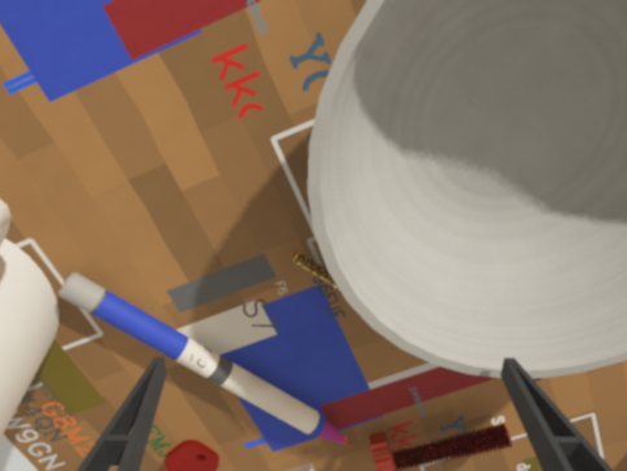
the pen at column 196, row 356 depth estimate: 197 millimetres
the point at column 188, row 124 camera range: 165 millimetres
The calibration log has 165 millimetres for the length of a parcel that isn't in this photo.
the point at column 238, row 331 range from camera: 204 millimetres
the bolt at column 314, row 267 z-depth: 187 millimetres
